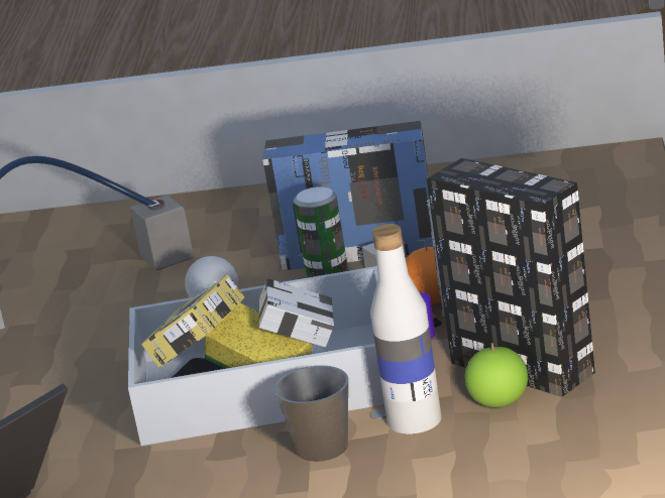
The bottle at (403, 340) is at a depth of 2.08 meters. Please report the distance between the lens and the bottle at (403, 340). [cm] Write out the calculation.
Distance = 208.0 cm (as stated)
No estimate is needed, so the answer is 208.0 cm.
